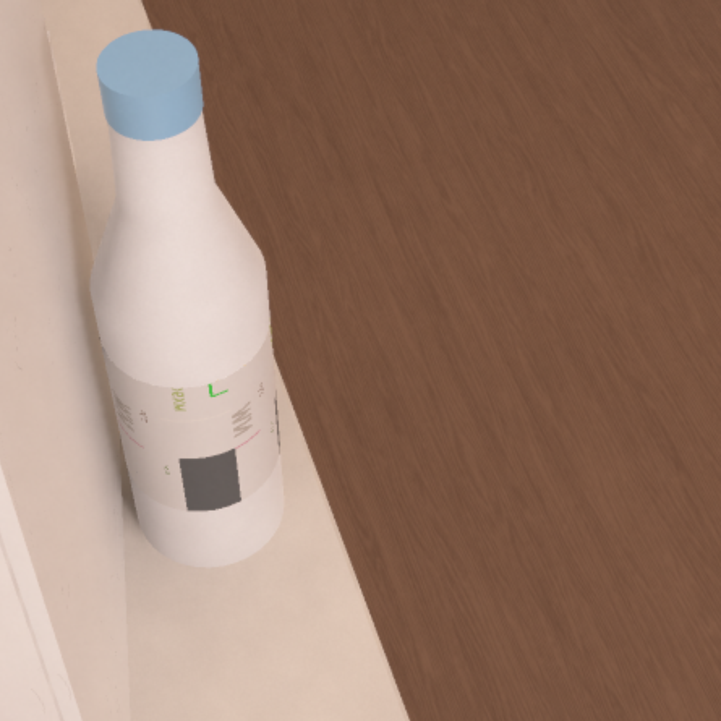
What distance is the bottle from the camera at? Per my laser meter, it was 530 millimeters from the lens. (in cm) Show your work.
Depth = 53.0 cm (your figure)
So the depth is 53.0 cm.
